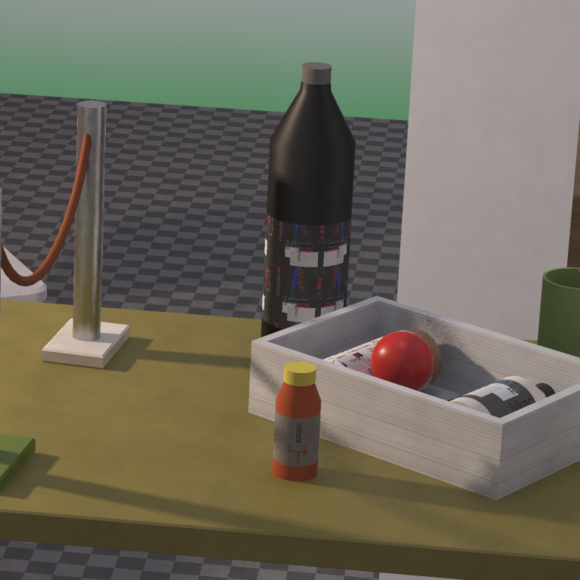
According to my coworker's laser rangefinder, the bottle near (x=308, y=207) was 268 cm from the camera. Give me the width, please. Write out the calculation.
Distance from the camera ~ 268.0 cm, as given
Edges: (267, 198), (352, 202)
Apparent span = sqrt((352 - 267)**2 + (202 - 198)**2) = 85 px
Focal length ~ 2620 px
Real span = distance from the camera * apparent span / focal length = 268.0 * 85 / 2620 = 8.7 cm
